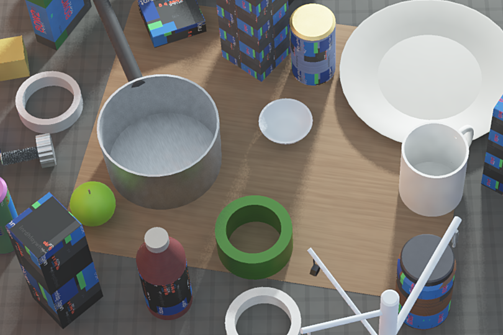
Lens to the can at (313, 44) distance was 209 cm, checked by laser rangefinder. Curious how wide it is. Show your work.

Depth = 209.0 cm (as stated)
Edges: (290, 44), (335, 44)
Apparent span = 335 - 290 = 45 px
Focal length ≈ 1440 px
Real span = depth × apparent span / focal length = 209.0 × 45 / 1440 = 6.5 cm
